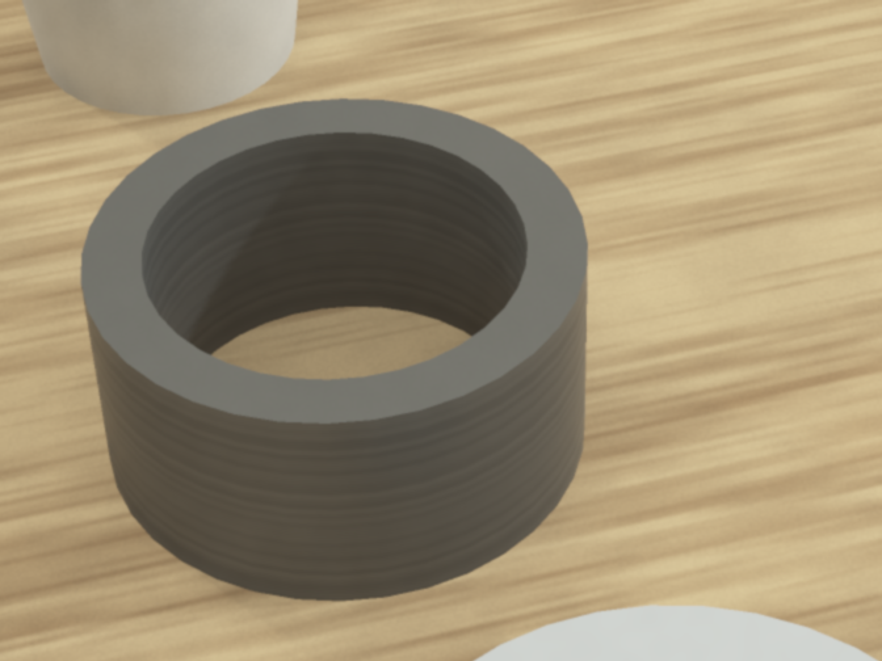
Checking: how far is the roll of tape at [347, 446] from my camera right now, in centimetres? 45.6 cm
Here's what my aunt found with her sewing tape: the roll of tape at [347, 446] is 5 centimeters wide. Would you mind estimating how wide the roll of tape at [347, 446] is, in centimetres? 5 cm
